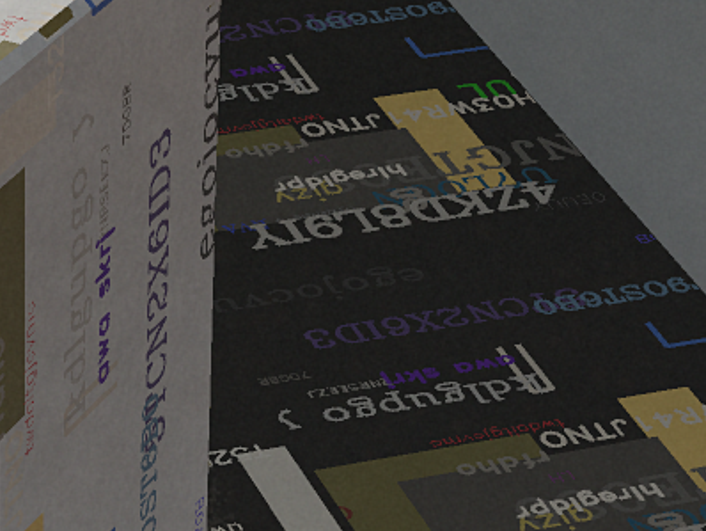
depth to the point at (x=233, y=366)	19.9 inches.
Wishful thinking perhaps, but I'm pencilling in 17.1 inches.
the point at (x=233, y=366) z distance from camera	19.9 inches.
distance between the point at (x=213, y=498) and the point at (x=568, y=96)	5.6 inches.
